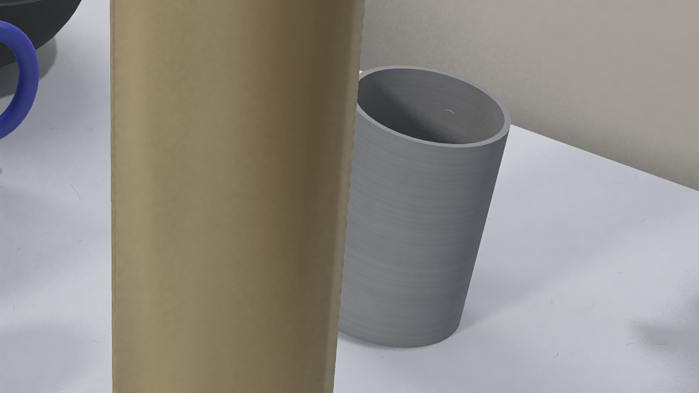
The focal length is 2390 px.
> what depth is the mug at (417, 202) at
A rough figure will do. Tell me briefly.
About 107cm.
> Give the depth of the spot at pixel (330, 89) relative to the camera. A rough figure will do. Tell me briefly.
60cm or so.
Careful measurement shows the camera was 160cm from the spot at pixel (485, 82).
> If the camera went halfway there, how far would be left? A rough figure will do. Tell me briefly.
That comes to 80cm.
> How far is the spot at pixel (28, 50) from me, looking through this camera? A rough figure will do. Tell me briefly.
Depth: 114cm.
